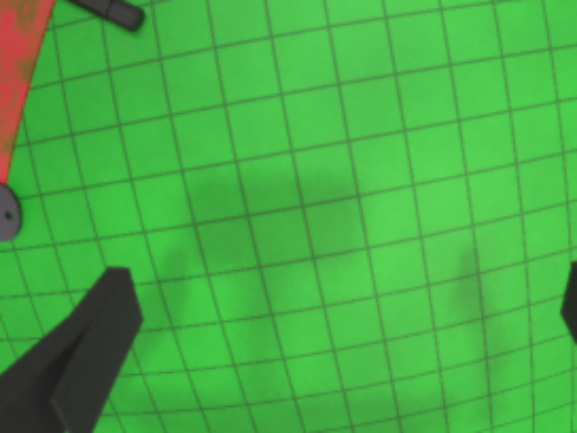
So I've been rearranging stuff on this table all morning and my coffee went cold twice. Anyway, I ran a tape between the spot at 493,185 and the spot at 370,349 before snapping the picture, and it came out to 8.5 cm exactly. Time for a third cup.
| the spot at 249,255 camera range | 20.6 cm |
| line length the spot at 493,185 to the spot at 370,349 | 8.5 cm |
